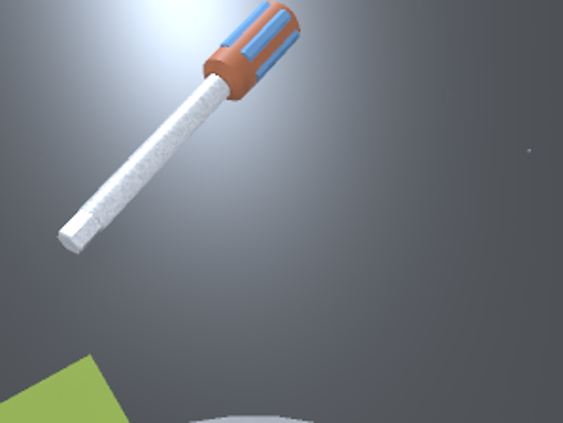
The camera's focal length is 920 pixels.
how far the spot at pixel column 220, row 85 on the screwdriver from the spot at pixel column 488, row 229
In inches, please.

~3.9 inches

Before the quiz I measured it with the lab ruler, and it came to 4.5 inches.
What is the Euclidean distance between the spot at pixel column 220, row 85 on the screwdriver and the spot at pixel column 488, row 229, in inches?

4.5 inches

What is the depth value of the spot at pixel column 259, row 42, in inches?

~14 inches

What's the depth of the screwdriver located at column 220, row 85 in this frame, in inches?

~13.7 inches

